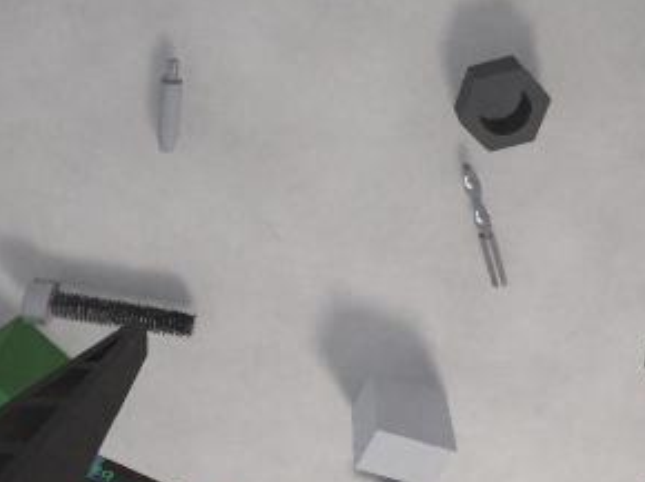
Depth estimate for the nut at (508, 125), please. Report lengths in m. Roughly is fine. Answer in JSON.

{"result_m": 0.35}

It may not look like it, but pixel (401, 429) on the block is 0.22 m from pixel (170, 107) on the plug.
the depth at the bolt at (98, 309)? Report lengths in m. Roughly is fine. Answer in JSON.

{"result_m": 0.41}

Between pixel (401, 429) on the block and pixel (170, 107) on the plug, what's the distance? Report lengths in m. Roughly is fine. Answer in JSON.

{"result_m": 0.22}

